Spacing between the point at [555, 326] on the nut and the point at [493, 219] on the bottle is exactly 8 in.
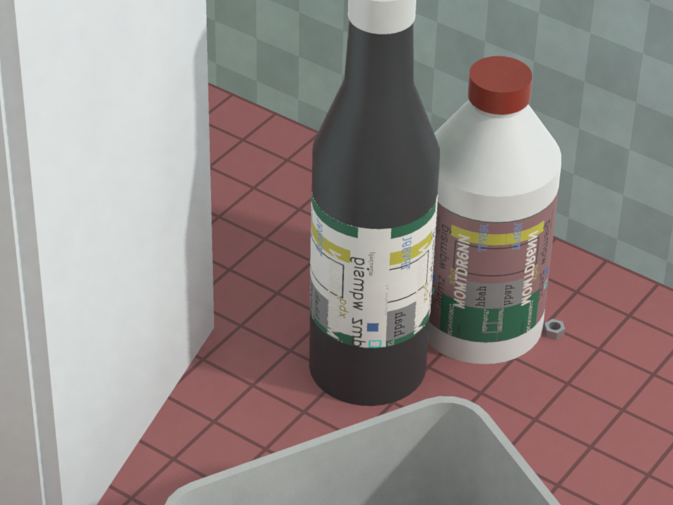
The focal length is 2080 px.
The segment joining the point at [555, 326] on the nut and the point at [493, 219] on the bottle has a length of 8 in.
